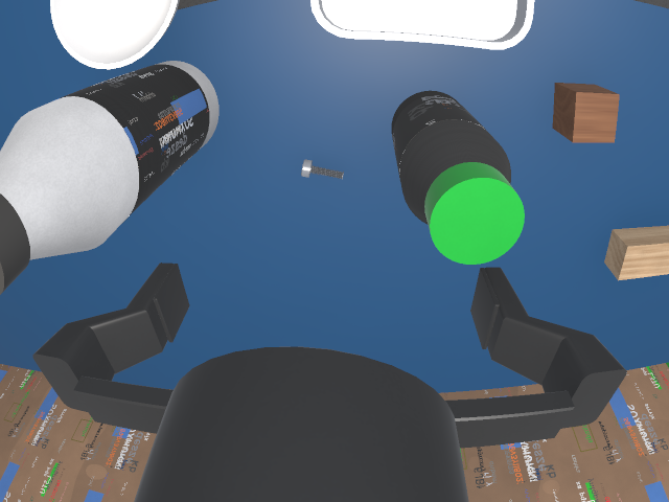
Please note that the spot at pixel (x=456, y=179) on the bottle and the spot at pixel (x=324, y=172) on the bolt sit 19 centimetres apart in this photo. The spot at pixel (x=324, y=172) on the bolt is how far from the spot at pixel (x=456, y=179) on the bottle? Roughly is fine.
19 centimetres
